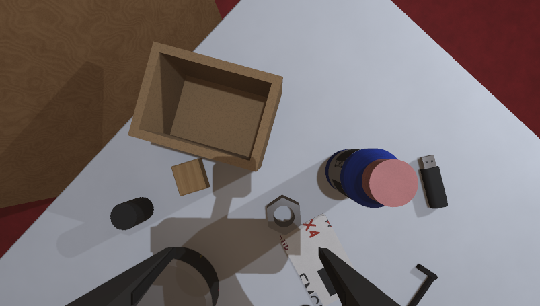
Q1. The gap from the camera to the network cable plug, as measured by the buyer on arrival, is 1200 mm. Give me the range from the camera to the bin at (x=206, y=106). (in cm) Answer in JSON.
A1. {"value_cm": 24.1}

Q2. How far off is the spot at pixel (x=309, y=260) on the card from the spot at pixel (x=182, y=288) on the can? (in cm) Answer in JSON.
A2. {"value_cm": 12.5}

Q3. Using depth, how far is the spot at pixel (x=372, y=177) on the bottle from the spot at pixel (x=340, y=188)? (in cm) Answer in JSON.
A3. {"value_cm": 5}

